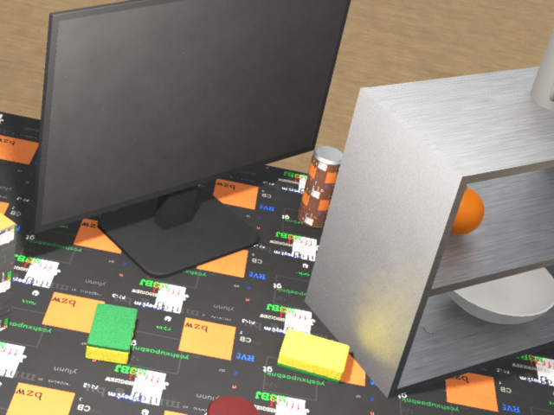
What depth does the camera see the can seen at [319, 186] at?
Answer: 1.79 metres
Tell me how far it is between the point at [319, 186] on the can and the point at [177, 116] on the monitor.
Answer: 0.3 metres
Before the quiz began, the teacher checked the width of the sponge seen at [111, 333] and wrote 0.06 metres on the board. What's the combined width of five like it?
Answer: 0.3 metres
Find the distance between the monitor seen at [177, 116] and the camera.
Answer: 1.71 metres
